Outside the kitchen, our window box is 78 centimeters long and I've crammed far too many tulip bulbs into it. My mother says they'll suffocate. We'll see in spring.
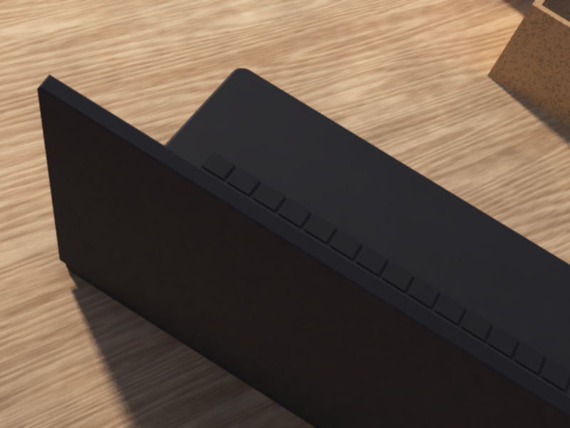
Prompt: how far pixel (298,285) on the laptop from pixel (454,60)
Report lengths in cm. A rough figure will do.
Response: 45 centimeters

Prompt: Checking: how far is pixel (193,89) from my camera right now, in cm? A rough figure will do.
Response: 73 centimeters

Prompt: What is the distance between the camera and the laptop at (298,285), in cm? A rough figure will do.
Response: 44 centimeters

